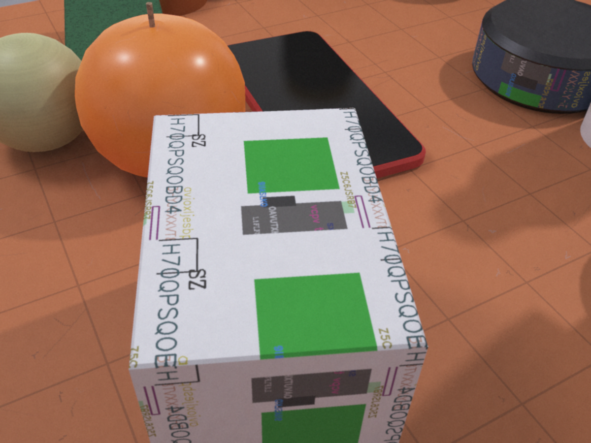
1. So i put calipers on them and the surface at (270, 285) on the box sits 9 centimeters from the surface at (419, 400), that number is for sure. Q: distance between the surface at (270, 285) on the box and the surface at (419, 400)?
9 centimeters
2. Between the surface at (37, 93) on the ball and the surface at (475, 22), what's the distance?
28 centimeters
